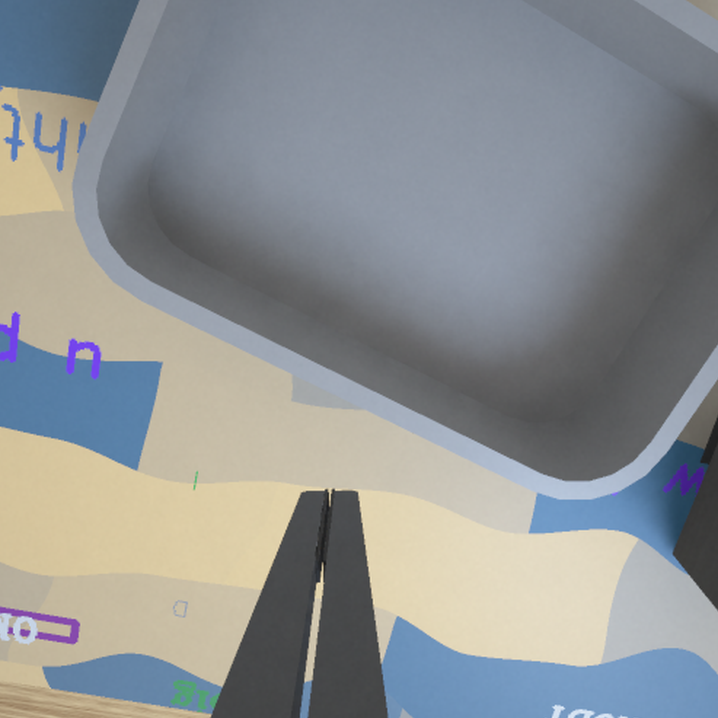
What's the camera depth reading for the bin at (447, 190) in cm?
Maybe 25.4 cm.
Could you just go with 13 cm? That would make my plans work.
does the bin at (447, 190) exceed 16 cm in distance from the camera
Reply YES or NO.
YES
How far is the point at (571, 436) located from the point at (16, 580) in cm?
Looks like 24.3 cm.
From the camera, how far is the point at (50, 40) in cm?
Maybe 24.1 cm.
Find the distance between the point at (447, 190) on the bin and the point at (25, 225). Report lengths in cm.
About 15.8 cm apart.
